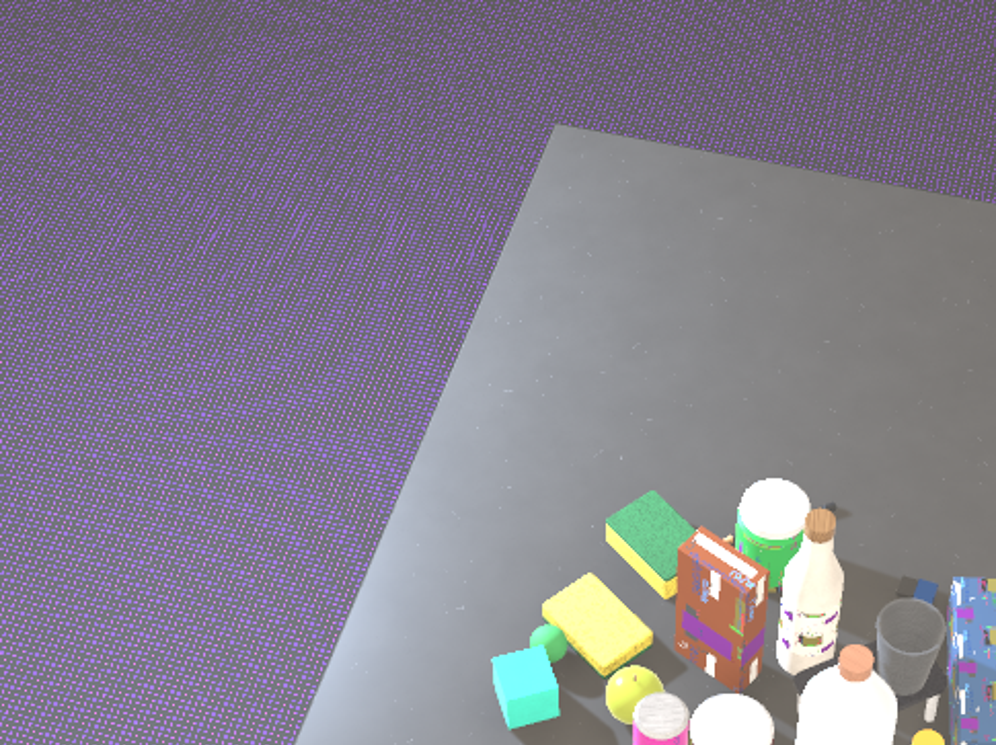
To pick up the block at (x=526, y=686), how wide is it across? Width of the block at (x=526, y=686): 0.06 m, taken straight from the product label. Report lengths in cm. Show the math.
Real size ≈ 6.0 cm (as stated)
So the width is 6.0 cm.
